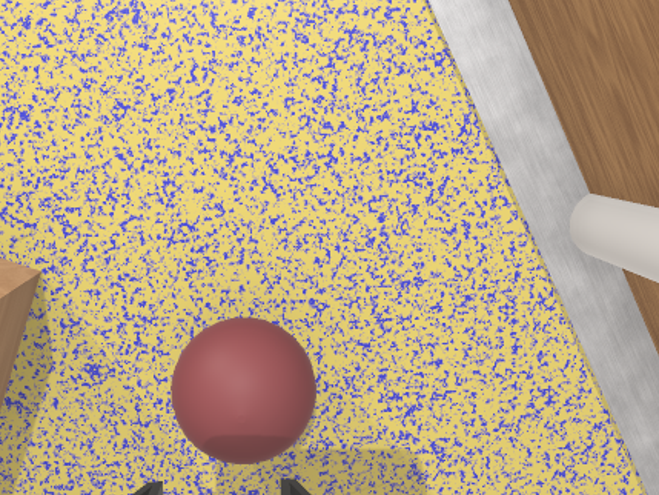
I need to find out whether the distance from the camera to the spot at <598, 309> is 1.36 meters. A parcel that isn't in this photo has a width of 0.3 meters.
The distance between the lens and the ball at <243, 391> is 0.19 meters.
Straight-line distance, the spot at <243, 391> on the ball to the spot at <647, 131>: 0.66 meters.
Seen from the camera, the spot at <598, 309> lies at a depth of 0.98 meters.
